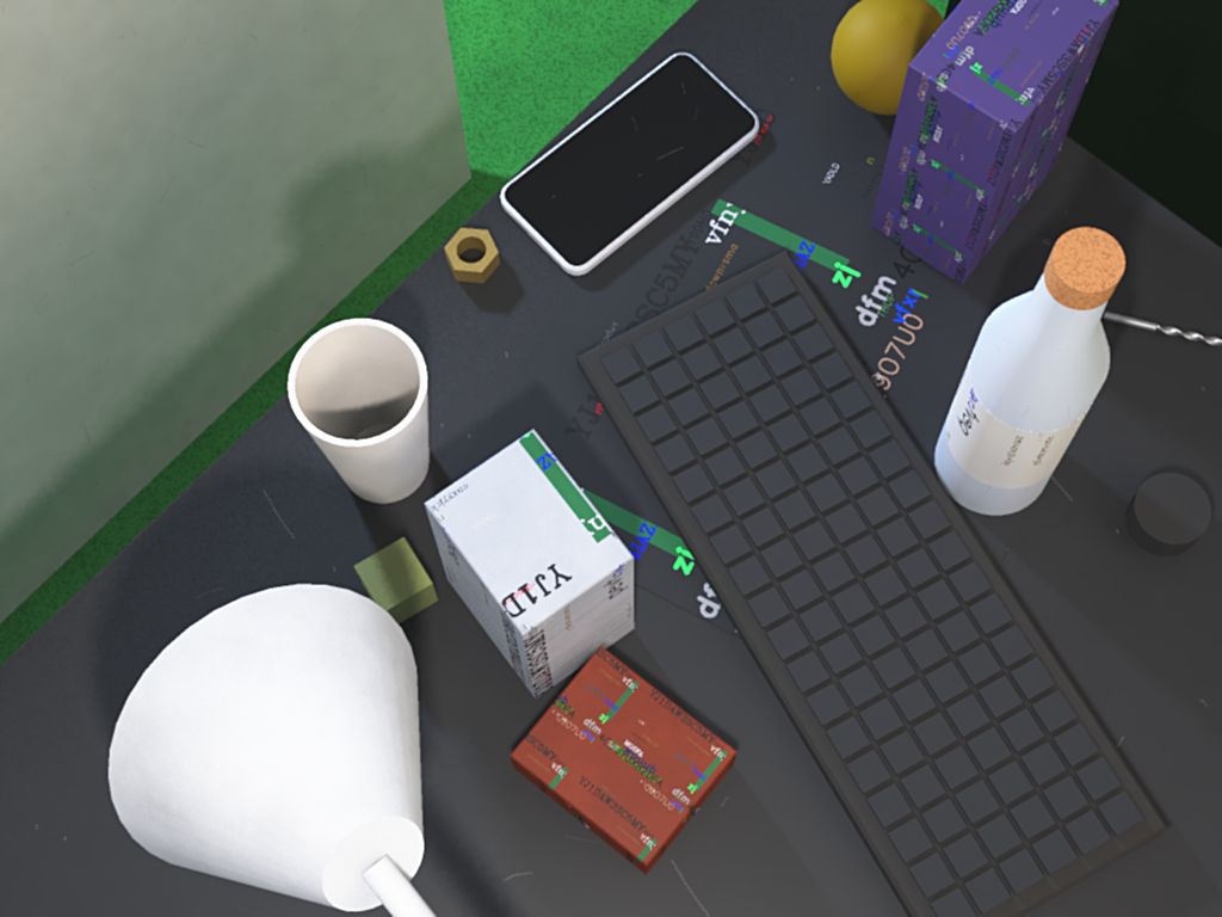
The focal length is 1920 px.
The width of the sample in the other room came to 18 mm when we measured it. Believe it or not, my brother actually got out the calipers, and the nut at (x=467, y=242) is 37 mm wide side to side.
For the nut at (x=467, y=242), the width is 37 mm.
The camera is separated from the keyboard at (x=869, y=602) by 1337 mm.
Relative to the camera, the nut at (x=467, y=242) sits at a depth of 1459 mm.
